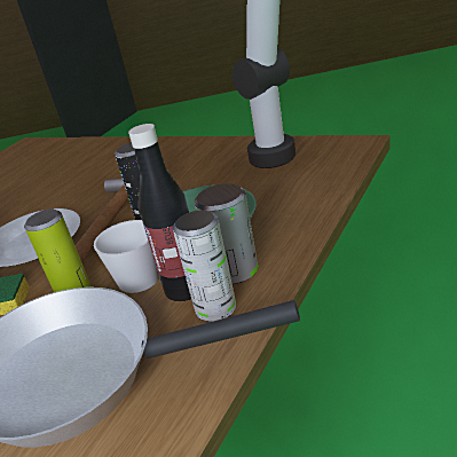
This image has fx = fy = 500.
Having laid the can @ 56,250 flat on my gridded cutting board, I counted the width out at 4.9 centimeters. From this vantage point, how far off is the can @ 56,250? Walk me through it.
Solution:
Real span ~ 4.9 cm, as given
Endpoints: (39, 259), (73, 245)
Span in pixels = sqrt((73 - 39)**2 + (259 - 245)**2) = 37 px
Depth = focal length * real span / span in pixels = 500 * 4.9 / 37 = 66.2 cm
